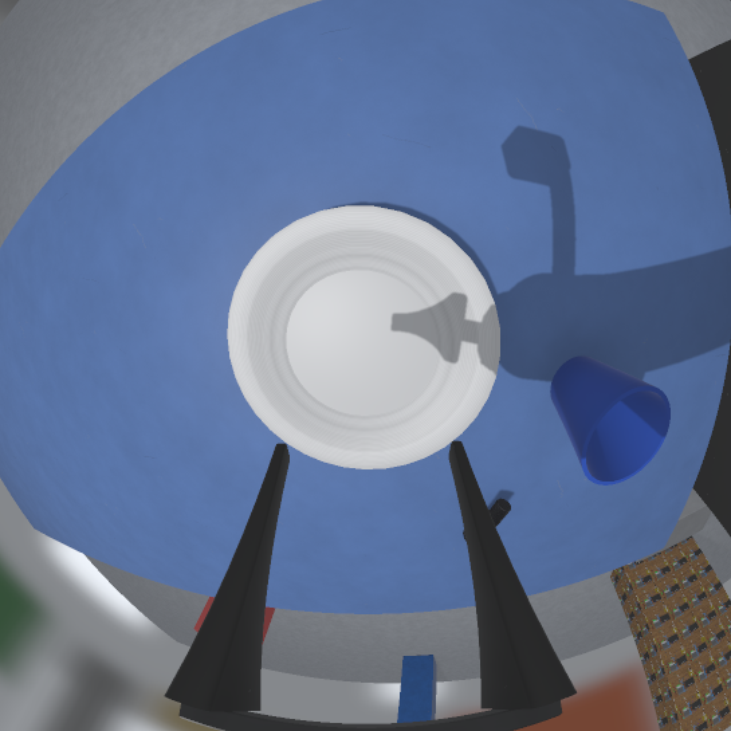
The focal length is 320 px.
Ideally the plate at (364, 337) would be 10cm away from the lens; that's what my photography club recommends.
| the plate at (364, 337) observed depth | 22cm. |
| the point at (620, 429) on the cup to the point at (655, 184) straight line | 19cm. |
